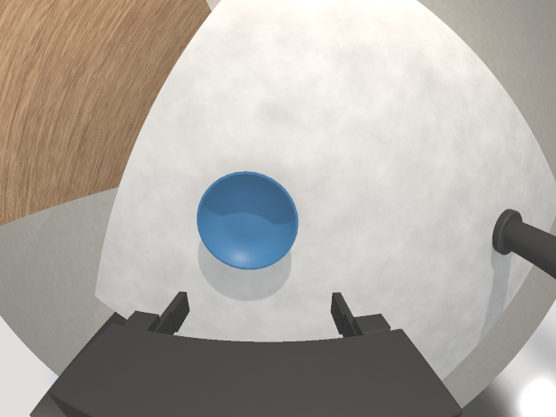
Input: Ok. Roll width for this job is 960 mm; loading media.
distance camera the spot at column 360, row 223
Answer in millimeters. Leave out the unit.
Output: 311
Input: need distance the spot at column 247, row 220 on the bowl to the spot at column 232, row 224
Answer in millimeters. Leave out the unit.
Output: 21
